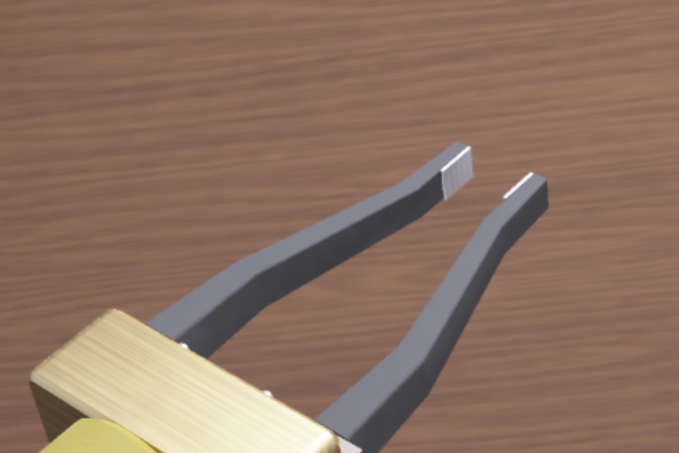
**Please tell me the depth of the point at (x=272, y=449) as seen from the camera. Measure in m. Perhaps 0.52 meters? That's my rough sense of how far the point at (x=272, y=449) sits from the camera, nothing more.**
0.468 meters

